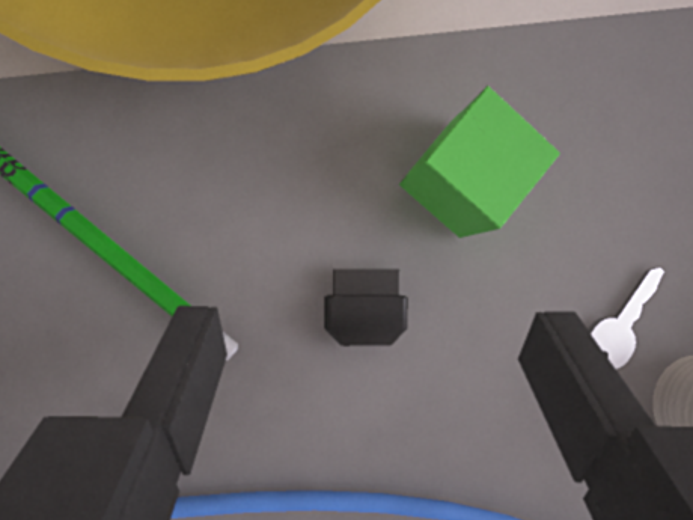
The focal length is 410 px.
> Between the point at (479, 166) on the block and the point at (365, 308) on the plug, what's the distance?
About 59 millimetres, straight-line.
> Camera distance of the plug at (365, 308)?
About 143 millimetres.
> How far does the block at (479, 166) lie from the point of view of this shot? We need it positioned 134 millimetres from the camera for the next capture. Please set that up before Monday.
Close to 126 millimetres.
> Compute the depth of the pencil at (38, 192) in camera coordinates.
It's about 132 millimetres away.
